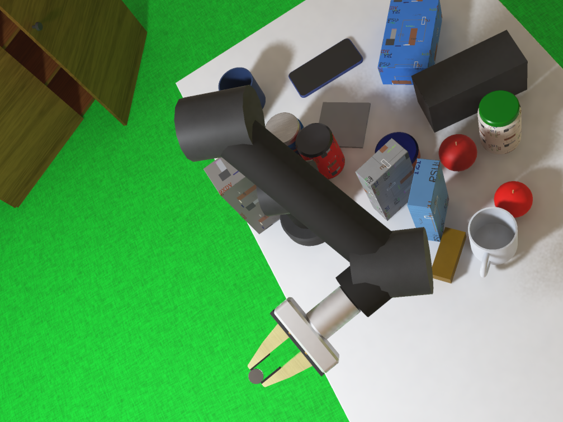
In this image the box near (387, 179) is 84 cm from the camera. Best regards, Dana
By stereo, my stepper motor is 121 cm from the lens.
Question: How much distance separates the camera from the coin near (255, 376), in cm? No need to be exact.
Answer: 66 cm

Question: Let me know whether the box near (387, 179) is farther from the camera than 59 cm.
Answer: yes

